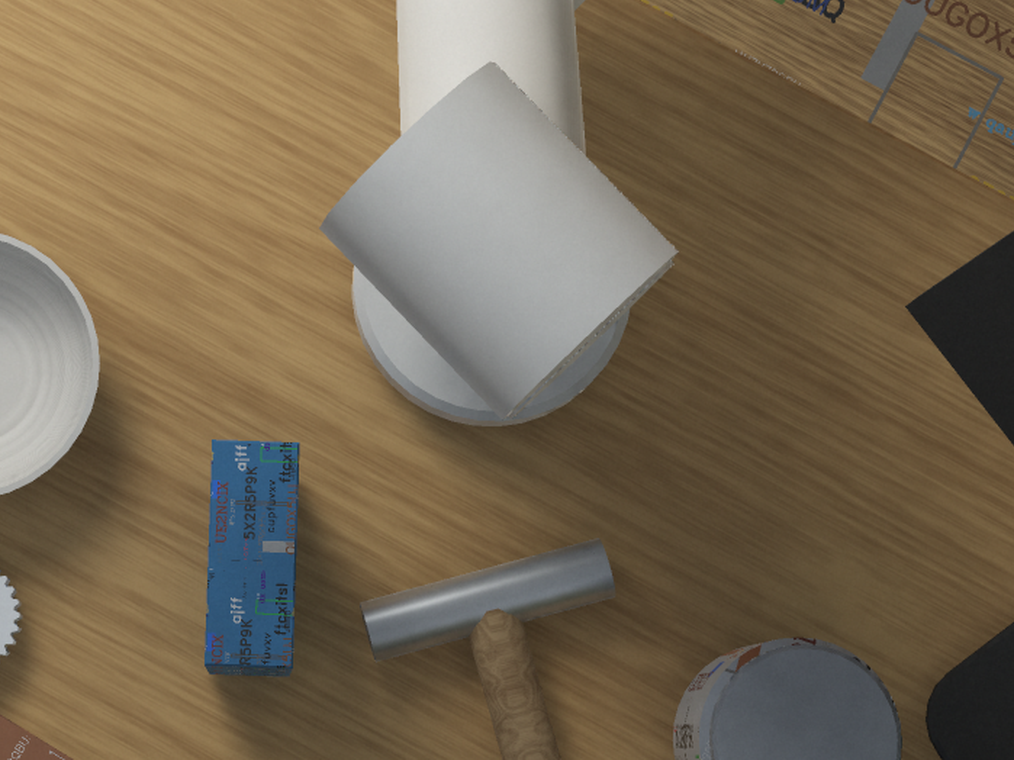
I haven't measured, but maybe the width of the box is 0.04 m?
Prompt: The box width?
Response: 0.03 m or so.

